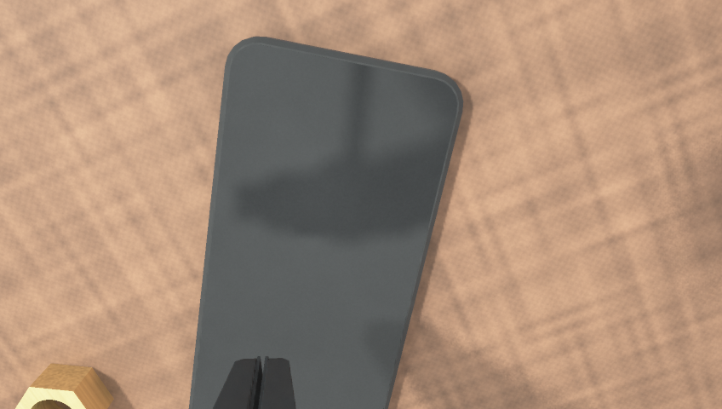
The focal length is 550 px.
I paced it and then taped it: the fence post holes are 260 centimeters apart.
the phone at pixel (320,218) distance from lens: 16.9 centimeters.
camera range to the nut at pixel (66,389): 18.5 centimeters.
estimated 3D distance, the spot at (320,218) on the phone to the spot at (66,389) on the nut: 10.6 centimeters.
